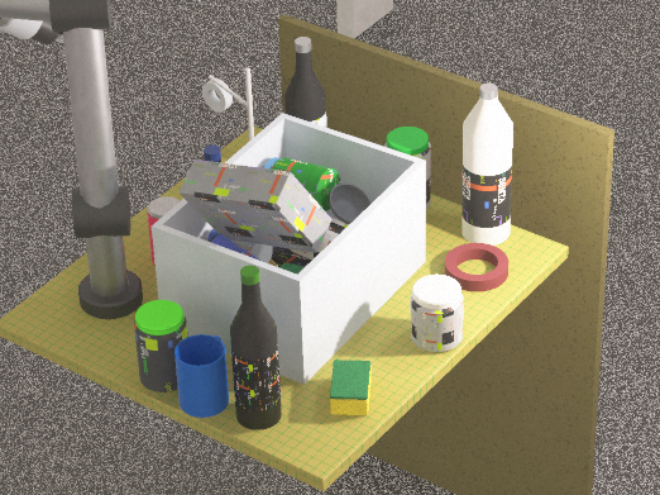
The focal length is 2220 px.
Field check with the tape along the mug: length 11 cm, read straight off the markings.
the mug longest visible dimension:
11 cm
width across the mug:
7 cm
